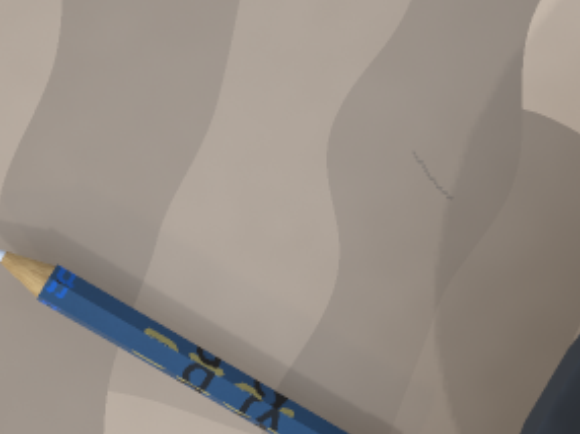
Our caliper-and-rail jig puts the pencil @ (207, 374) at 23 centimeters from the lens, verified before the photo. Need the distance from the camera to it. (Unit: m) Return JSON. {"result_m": 0.23}
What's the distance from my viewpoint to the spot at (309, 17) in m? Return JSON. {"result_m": 0.226}
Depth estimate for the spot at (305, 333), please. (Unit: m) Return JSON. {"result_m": 0.239}
